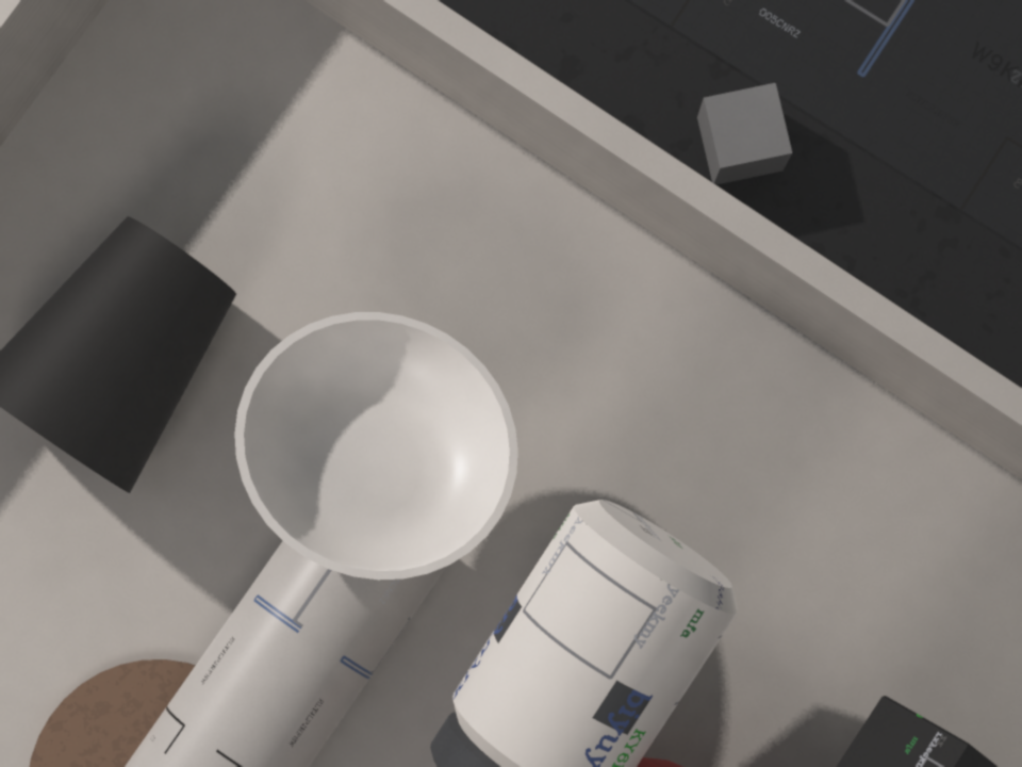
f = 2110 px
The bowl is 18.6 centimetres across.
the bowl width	18.6 centimetres
